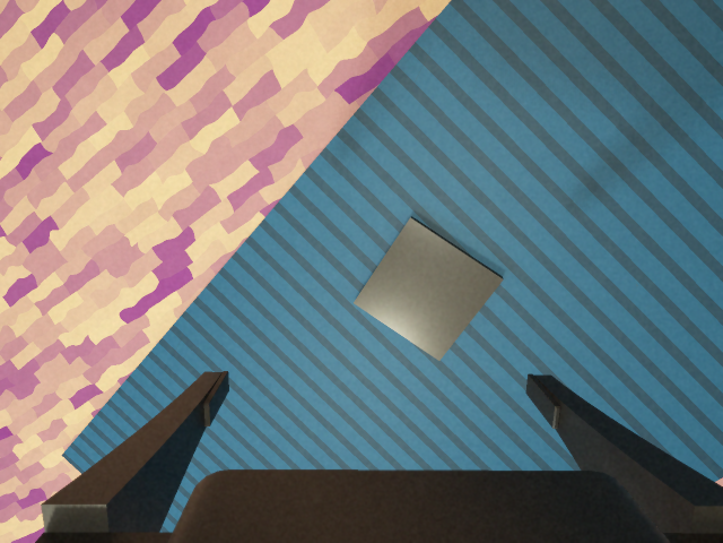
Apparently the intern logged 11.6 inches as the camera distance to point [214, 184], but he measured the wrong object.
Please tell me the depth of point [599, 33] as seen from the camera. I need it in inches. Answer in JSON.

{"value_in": 7.9}

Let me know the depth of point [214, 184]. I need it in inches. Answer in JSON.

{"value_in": 10.1}

